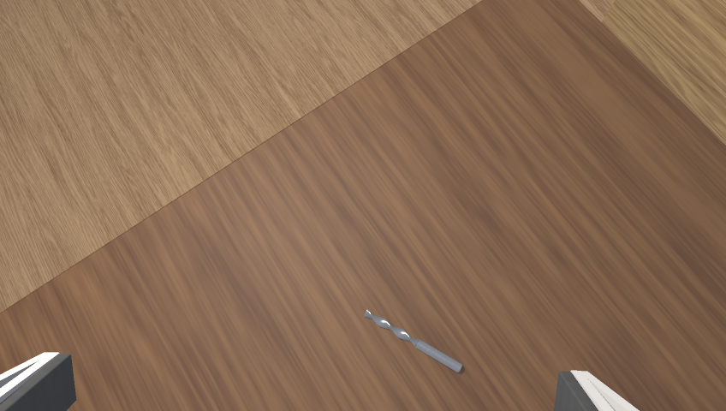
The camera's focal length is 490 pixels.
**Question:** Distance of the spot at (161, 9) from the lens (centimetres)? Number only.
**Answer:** 131.9

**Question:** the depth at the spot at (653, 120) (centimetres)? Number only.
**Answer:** 39.7

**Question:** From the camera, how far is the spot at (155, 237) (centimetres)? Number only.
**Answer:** 40.7

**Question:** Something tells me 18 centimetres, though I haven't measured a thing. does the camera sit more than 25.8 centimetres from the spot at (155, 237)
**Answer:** Yes

